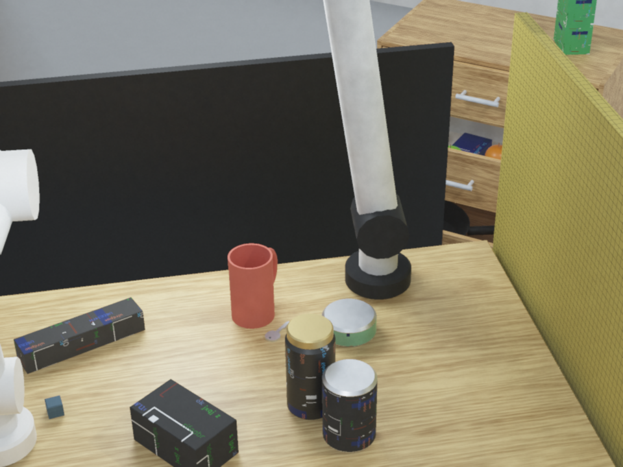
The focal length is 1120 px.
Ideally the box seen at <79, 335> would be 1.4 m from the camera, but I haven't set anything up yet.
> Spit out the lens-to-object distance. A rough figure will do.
1.7 m
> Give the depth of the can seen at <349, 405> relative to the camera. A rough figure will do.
1.5 m
